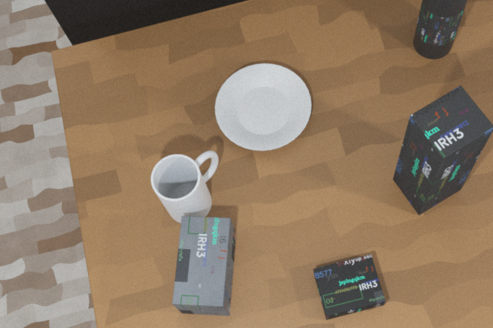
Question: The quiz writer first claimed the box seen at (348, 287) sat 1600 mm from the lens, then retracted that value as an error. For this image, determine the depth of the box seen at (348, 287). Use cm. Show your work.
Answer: Actual span ≈ 8.2 cm
Edge pixels: (319, 294), (378, 279)
Span in the image = √((378 − 319)² + (294 − 279)²) = 61 px
Focal length ≈ 720 px
Depth = focal length × actual span ÷ span in the image = 720 × 8.2 ÷ 61 = 96.8 cm
